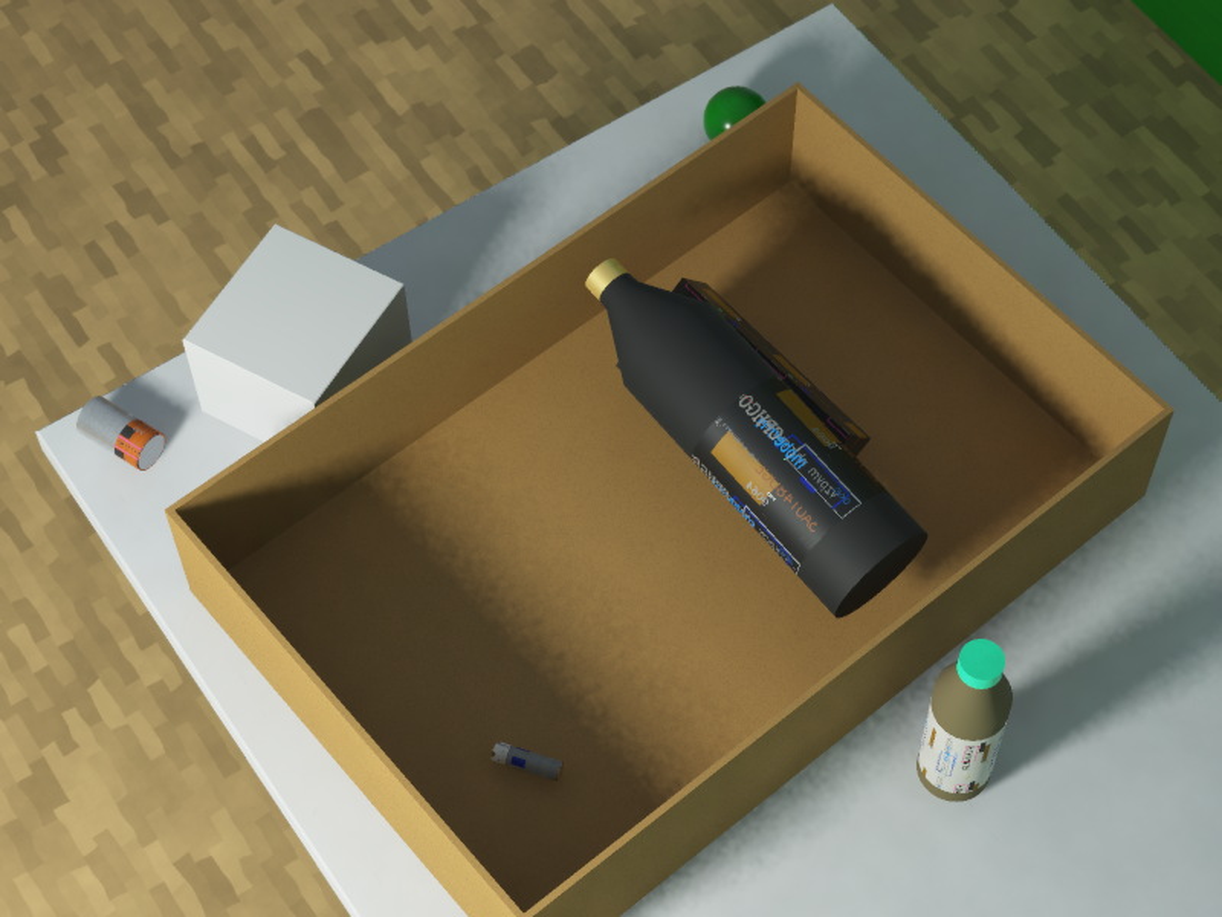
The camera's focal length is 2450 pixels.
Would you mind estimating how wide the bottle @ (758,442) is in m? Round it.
About 0.1 m.

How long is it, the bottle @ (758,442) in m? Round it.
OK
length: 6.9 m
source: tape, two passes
I think there's been a mix-up: it looks like 0.3 m, not 6.9 m.

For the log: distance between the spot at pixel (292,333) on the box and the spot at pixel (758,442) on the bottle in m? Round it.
About 0.4 m.

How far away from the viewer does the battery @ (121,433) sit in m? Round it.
About 1.9 m.

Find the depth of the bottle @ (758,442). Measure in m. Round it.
About 1.7 m.

